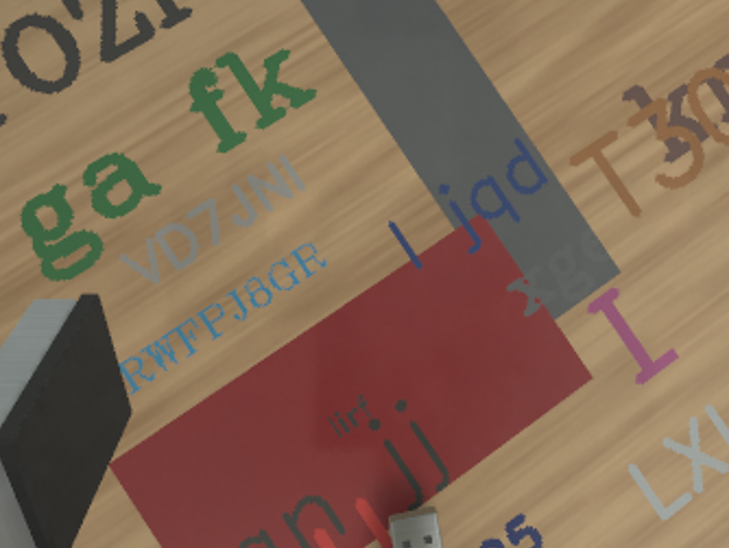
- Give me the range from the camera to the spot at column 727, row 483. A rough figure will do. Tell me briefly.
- The spot at column 727, row 483 sits about 0.21 m away.
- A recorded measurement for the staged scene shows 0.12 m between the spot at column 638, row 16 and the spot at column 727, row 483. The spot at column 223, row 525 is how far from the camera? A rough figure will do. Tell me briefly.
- It's 0.22 m away.
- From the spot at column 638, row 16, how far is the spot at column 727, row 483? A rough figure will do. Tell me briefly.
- The stated value is 0.12 m.
